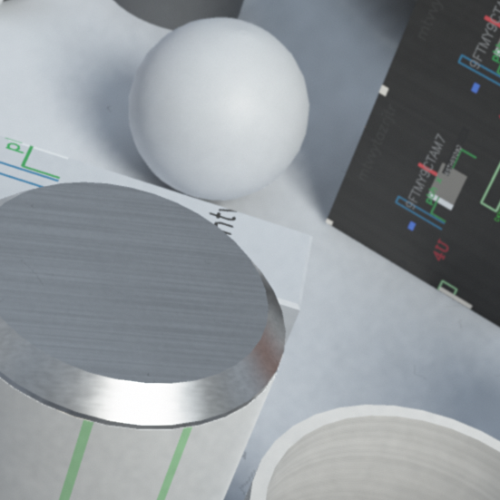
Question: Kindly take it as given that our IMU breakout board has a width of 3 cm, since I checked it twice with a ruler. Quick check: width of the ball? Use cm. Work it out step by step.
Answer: Depth ≈ 44.5 cm
Endpoints: (138, 149), (299, 69)
Size in the image = √((299 − 138)² + (149 − 69)²) = 180 px
Focal length ≈ 1450 px
Physical size = depth × size in the image ÷ focal length = 44.5 × 180 ÷ 1450 = 5.5 cm
